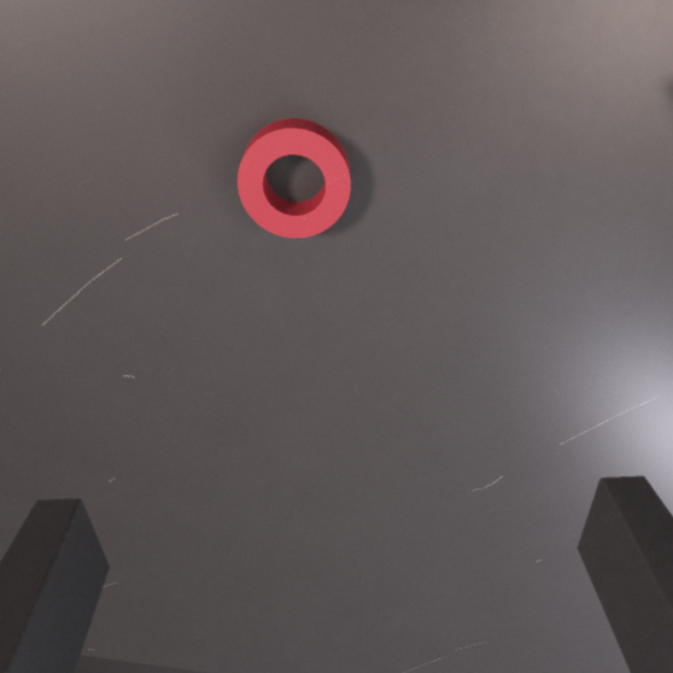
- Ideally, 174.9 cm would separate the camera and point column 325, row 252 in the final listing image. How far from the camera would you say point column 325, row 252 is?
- 33.4 cm.
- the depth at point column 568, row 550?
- 49.6 cm.
